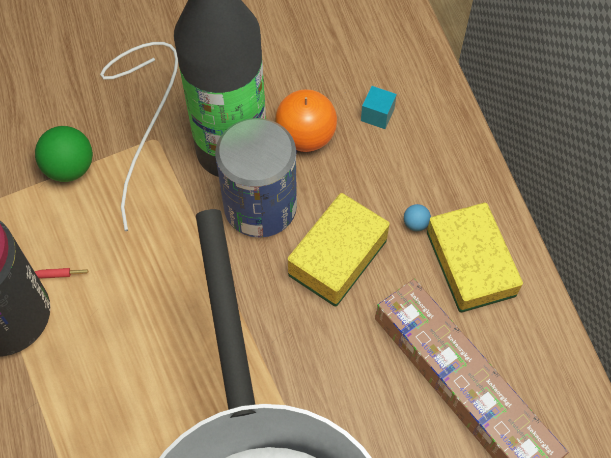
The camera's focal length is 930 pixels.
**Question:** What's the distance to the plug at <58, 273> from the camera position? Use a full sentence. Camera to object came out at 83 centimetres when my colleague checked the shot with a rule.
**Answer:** The depth of the plug at <58, 273> is 83 centimetres.

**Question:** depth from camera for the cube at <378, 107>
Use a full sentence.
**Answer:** The distance from the camera to the cube at <378, 107> is 89 centimetres.

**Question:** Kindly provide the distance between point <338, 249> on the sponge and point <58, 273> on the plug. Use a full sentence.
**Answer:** Taking depth into account, point <338, 249> on the sponge and point <58, 273> on the plug are 25 centimetres apart.

